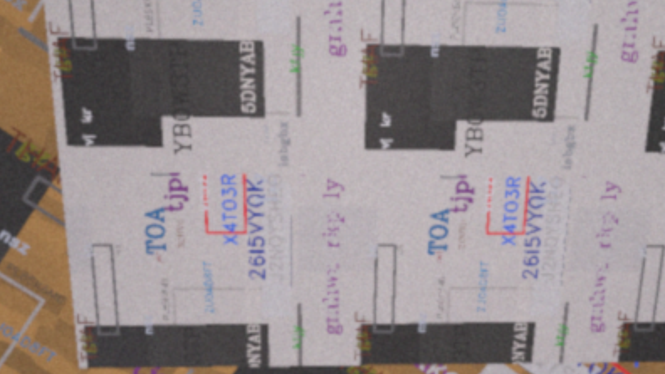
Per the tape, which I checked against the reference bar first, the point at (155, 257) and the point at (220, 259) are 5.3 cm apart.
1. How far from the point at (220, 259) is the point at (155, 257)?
5.3 cm
